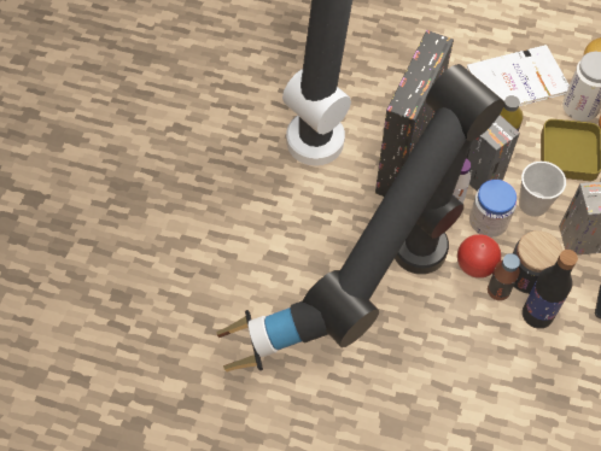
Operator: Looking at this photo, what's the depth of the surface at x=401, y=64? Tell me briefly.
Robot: 6.8 feet from the camera.
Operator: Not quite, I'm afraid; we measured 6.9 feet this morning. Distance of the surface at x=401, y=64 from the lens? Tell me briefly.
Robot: Depth: 6.9 feet.
